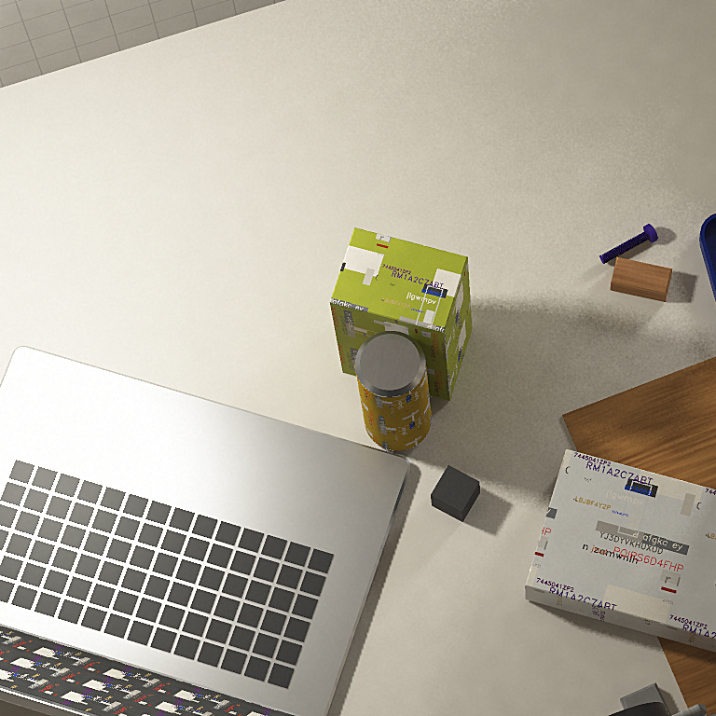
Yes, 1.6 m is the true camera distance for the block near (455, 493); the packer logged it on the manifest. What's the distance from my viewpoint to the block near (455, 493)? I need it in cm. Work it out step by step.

Depth ≈ 160.0 cm (as stated)
So the depth is 160.0 cm.
